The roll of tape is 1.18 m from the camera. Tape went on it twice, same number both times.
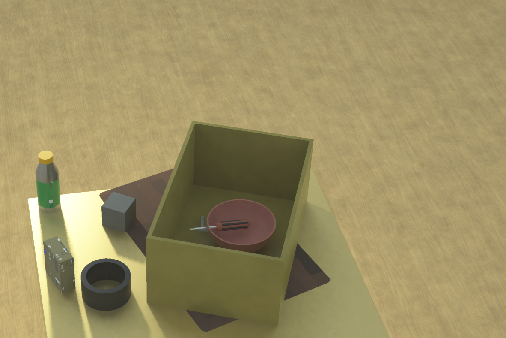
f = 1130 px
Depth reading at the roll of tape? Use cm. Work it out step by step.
Depth = 118.0 cm, as given
No estimate is needed, so the answer is 118.0 cm.
